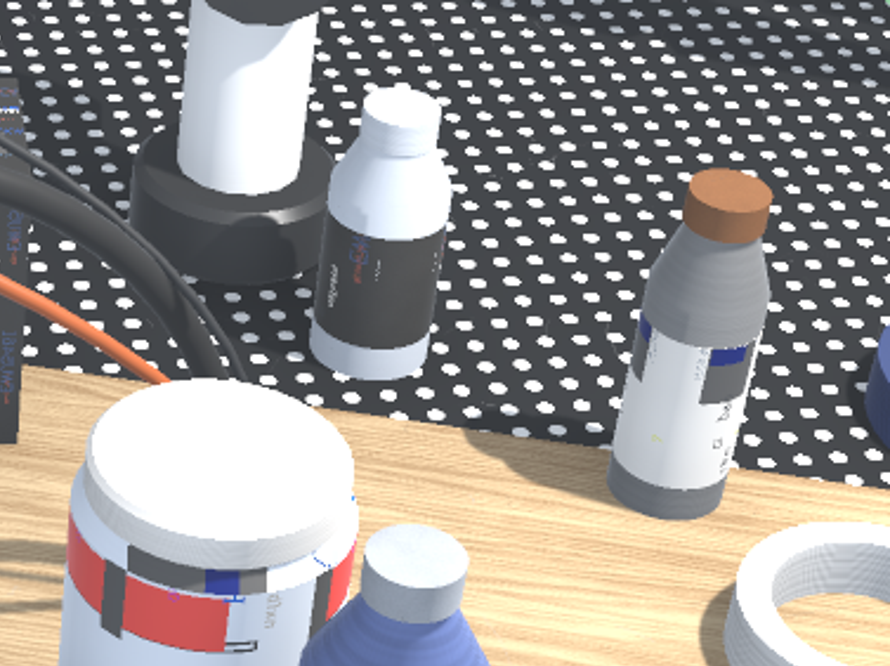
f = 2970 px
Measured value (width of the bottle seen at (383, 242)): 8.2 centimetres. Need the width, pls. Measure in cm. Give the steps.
Real size = 8.2 cm, as given
There's nothing to calculate: the width is 8.2 cm.
